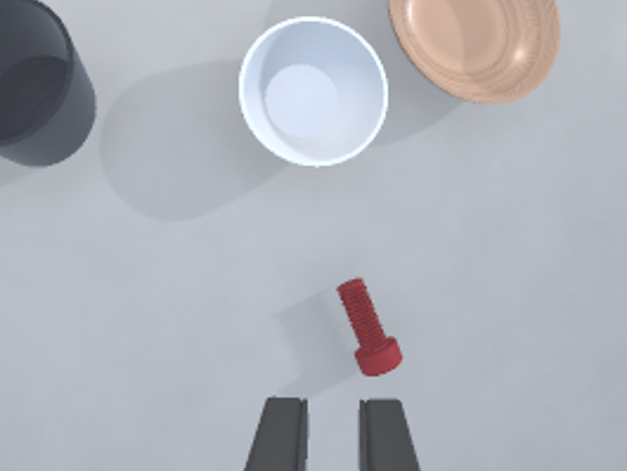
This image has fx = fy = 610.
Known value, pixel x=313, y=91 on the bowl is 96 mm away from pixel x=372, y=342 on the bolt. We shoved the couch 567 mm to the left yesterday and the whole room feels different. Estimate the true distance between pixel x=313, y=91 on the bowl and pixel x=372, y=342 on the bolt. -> 96 mm
